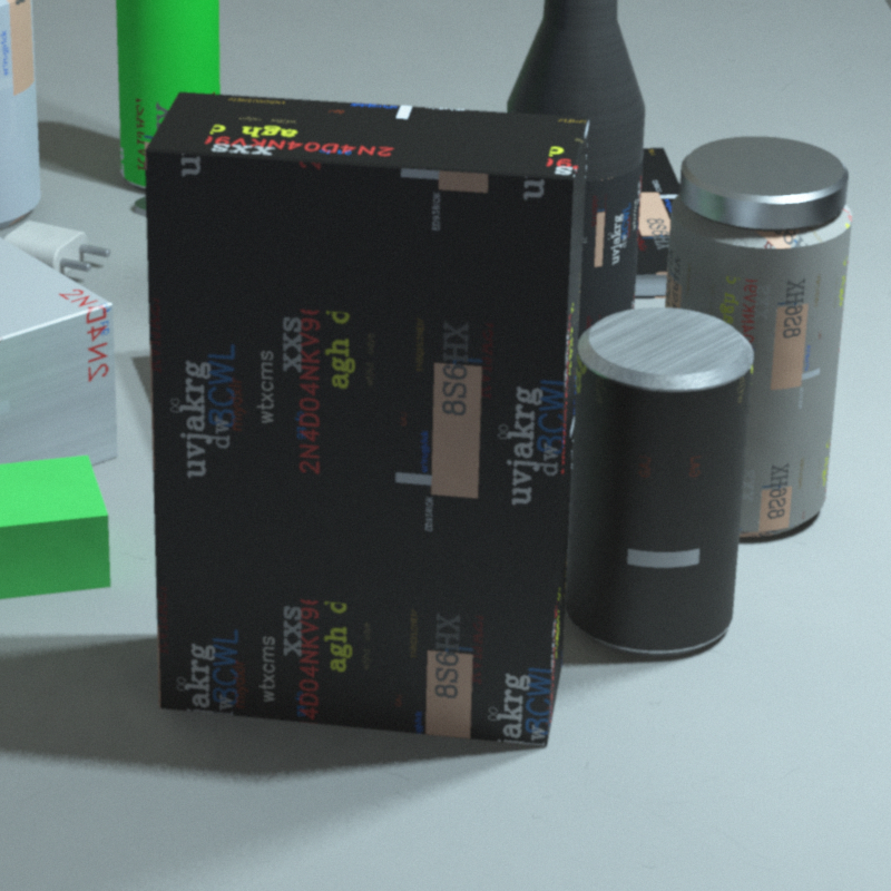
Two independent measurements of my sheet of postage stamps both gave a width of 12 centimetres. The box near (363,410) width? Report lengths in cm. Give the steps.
Distance ~ 105.1 cm
Edges: (151, 408), (573, 429)
Span in the image = sqrt((573 - 151)**2 + (429 - 408)**2) = 423 px
Focal length ~ 2970 px
Physical span = distance * span in the image / focal length = 105.1 * 423 / 2970 = 15.0 cm
